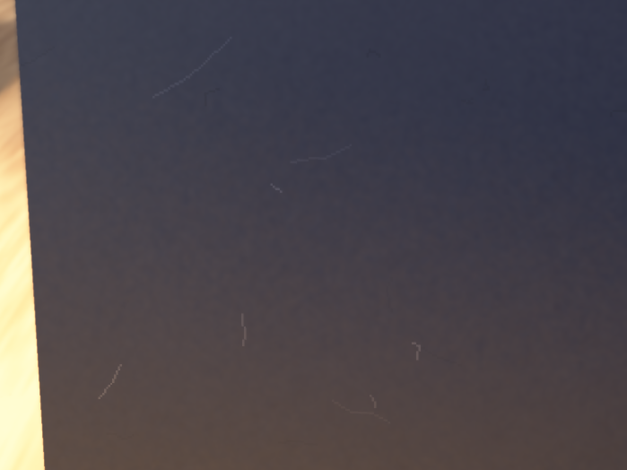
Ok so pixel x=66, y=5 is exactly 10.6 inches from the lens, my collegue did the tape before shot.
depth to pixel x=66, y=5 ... 10.6 inches
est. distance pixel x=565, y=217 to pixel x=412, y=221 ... 0.9 inches
